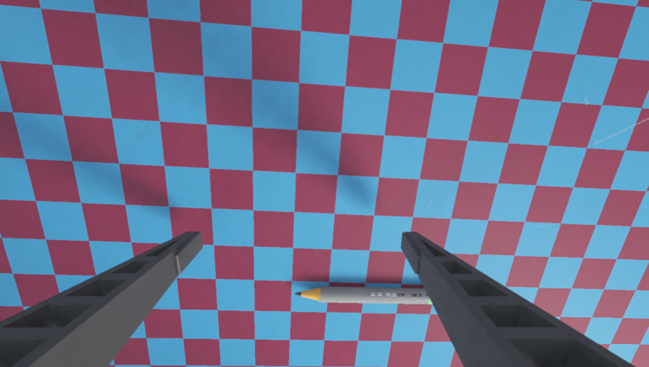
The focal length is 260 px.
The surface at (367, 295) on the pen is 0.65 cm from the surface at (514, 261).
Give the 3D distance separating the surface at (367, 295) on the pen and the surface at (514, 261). That 0.65 cm doesn't fit this picture. I'd estimate 8.5 cm.
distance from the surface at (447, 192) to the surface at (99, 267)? 18.3 cm
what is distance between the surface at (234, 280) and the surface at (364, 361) 9.5 cm
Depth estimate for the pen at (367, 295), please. 14 cm
